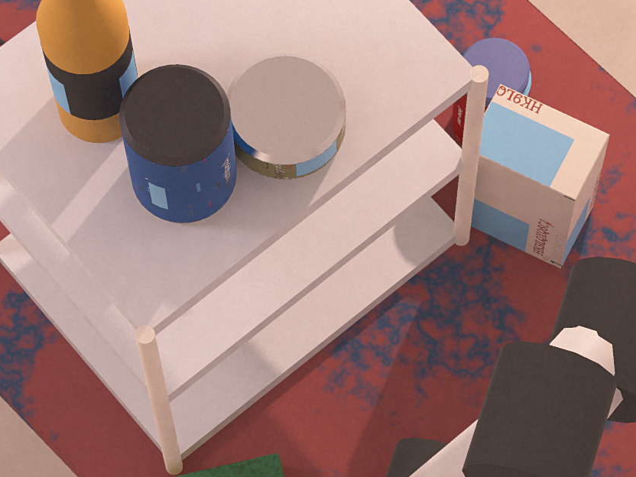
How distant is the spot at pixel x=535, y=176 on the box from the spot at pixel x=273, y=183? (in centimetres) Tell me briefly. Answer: Roughly 27 cm.
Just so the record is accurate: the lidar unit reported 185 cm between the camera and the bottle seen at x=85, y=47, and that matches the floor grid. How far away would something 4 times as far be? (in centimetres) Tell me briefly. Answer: Going by the figure you gave, it's 740 cm.
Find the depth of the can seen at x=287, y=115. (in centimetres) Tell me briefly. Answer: 196 cm from the camera.
